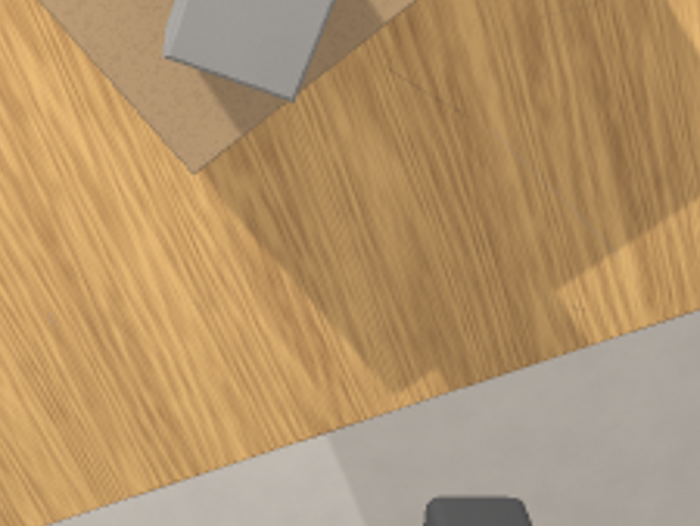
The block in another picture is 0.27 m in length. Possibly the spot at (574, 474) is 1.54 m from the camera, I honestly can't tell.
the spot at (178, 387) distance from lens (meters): 0.39
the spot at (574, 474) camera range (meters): 1.44
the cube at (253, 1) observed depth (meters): 0.23
